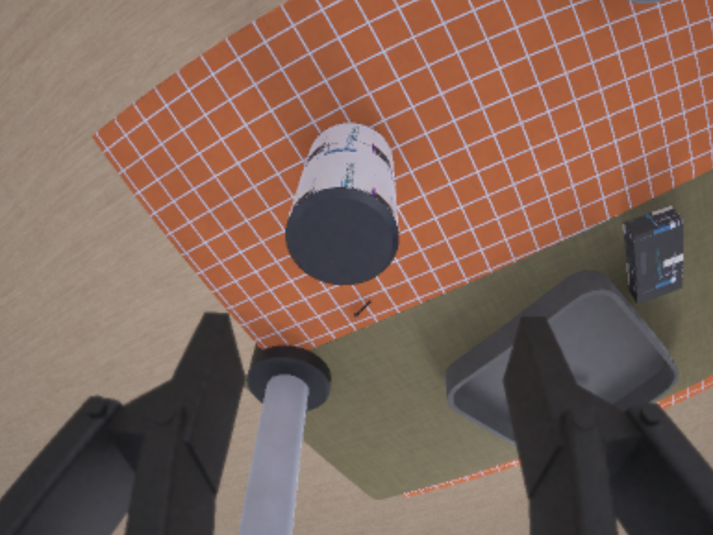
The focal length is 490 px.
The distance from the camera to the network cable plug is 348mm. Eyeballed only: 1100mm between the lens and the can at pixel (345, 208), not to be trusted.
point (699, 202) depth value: 380mm
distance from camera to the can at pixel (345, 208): 263mm
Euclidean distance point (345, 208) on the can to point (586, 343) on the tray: 351mm
